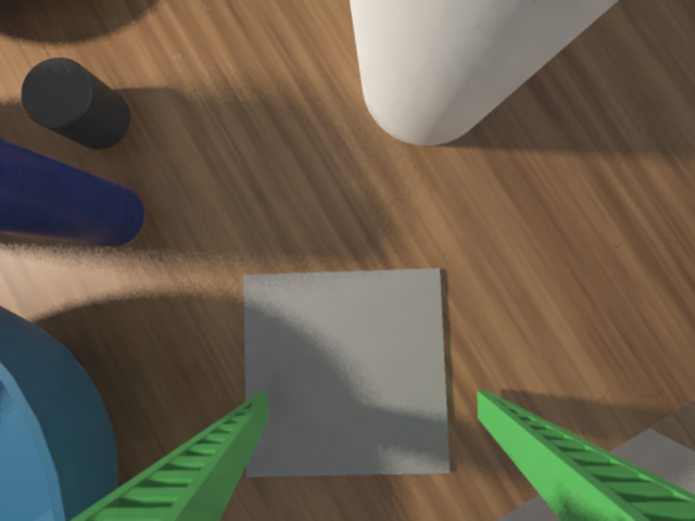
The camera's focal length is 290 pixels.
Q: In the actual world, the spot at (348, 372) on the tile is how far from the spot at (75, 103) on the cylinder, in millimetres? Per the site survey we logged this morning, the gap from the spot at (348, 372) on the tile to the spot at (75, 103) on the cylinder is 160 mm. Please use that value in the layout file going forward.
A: 160
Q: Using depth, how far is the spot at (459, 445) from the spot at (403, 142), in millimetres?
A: 140
